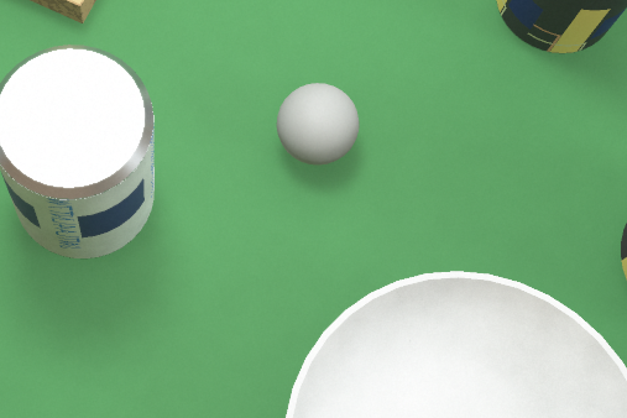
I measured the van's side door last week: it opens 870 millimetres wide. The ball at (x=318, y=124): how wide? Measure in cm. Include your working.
Depth: about 60.5 cm
Opposite edges: (277, 124), (358, 124)
Span in the image = 358 - 277 = 81 px
Focal length: about 1180 px
Physical span = depth * span in the image / focal length = 60.5 * 81 / 1180 = 4.2 cm
